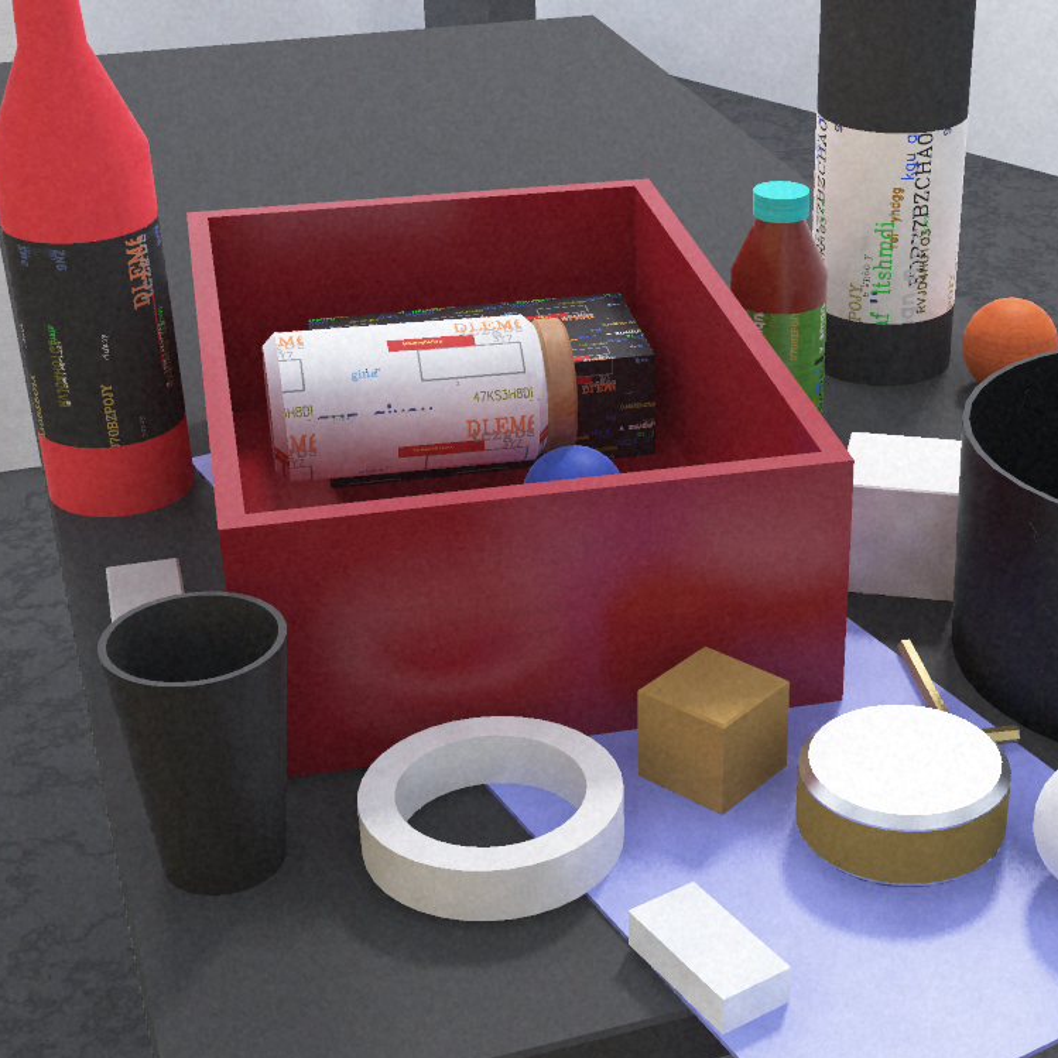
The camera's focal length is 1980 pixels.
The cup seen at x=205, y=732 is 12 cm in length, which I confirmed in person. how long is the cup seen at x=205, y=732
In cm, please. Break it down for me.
Real size = 12.0 cm (as stated)
No estimate is needed, so the answer is 12.0 cm.
